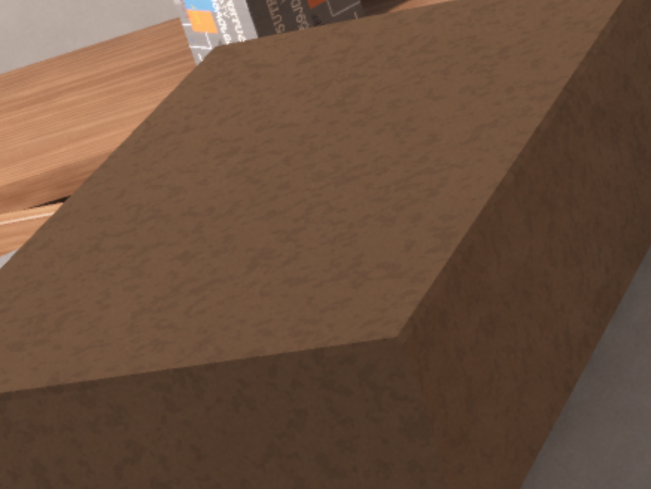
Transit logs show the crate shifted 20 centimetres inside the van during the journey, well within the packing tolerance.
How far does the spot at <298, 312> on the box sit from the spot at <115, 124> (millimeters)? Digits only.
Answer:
1274
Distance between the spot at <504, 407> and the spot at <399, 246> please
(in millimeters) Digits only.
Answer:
24
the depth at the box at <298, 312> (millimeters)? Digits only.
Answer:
344
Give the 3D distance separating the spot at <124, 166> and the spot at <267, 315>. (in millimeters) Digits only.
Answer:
80
